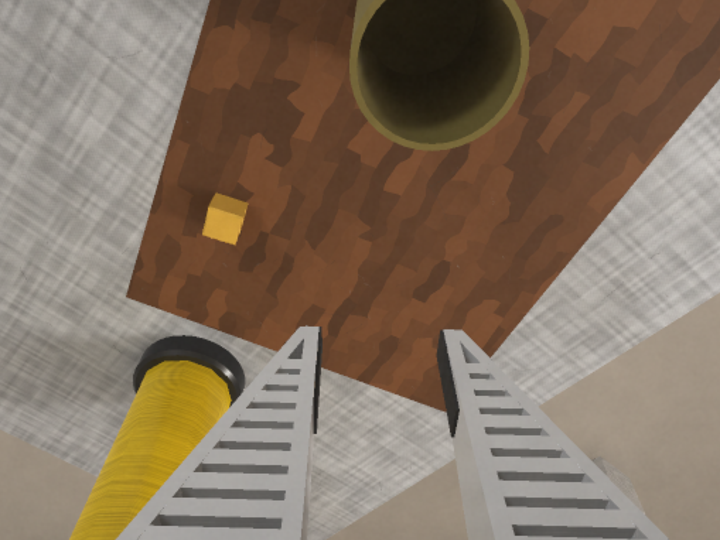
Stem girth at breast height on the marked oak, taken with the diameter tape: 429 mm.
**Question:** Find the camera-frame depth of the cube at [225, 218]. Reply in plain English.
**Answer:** 366 mm.

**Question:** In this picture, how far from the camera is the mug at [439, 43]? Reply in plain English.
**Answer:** Roughly 324 mm from the viewpoint.

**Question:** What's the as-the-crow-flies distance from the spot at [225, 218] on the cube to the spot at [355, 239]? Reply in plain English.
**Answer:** ~91 mm

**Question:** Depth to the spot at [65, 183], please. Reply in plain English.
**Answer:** Somewhere near 379 mm.

